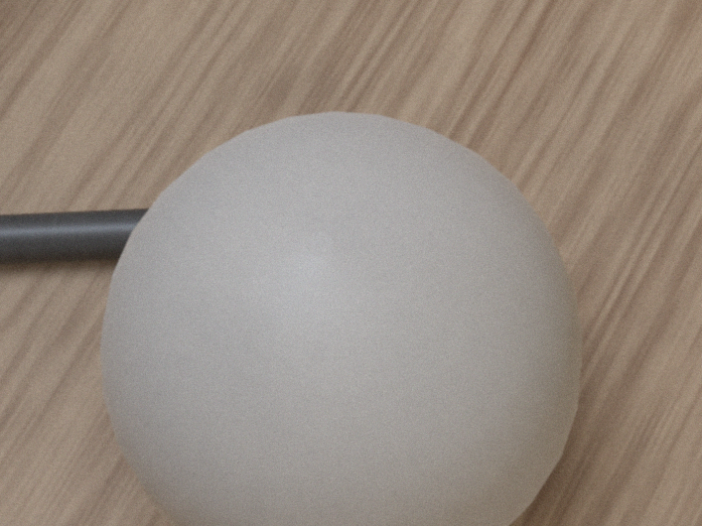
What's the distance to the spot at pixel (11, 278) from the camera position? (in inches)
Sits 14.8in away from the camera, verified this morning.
14.8in
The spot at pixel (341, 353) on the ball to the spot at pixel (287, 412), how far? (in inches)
approximately 0.4in
